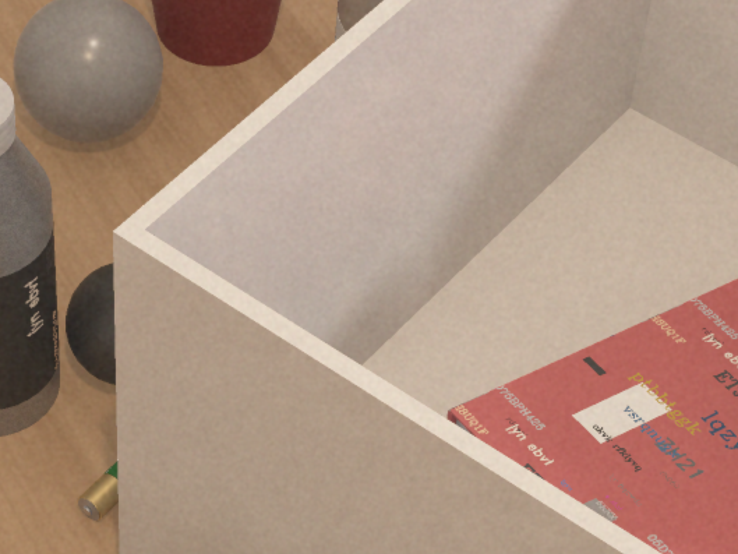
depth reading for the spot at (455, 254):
92.6 centimeters
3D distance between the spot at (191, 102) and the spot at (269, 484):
28.4 centimeters
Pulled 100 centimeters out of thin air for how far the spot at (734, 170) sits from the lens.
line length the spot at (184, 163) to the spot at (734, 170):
20.8 centimeters
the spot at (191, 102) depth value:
99.2 centimeters
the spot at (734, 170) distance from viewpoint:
98 centimeters
